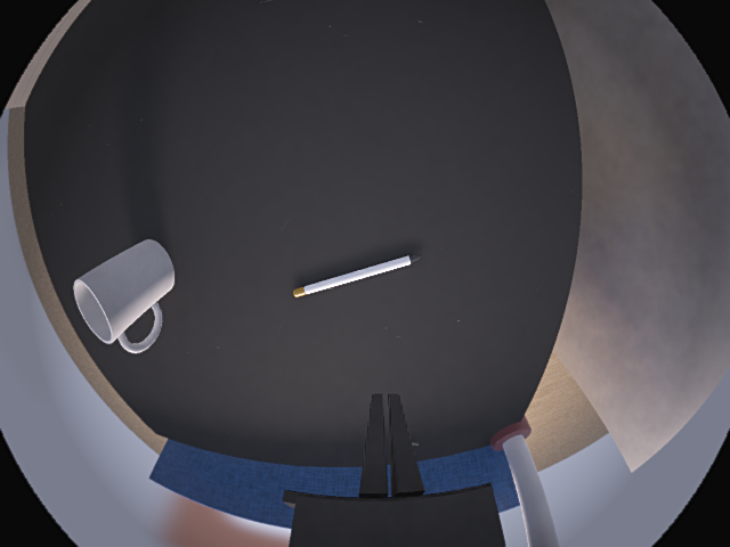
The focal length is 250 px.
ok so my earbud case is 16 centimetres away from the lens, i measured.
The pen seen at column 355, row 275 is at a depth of 21.6 centimetres.
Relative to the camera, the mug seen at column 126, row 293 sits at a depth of 15 centimetres.
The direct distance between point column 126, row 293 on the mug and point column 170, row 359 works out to 20.2 centimetres.
